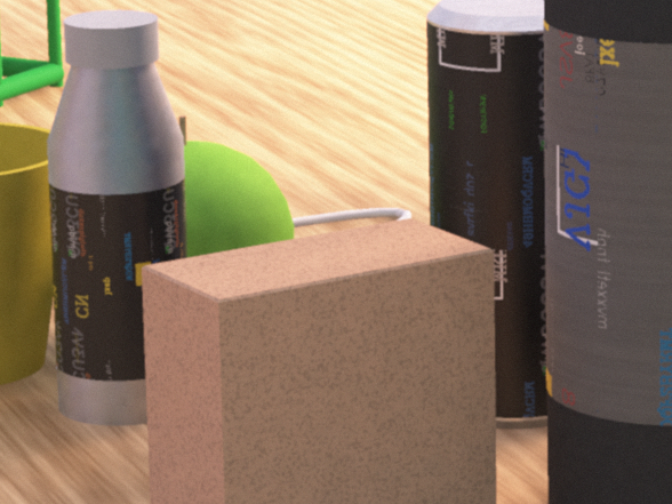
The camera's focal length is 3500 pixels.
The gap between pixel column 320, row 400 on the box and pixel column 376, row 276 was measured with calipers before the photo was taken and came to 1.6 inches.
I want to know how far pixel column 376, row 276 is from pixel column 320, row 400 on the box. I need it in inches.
Straight line: 1.6 inches.
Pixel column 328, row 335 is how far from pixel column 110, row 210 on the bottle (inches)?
It comes to 6.3 inches.
